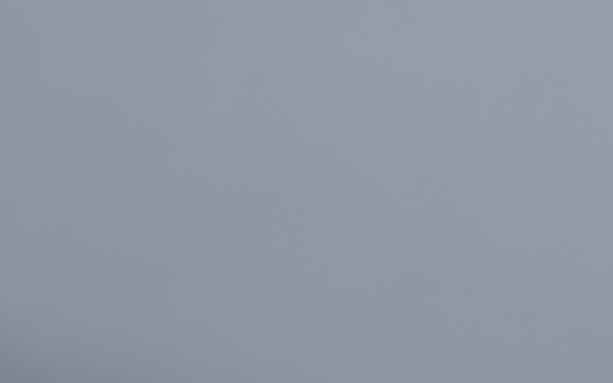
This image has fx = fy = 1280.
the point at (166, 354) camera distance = 10.3 inches
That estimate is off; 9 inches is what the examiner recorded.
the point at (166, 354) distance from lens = 9 inches
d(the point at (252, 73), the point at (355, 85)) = 0.6 inches
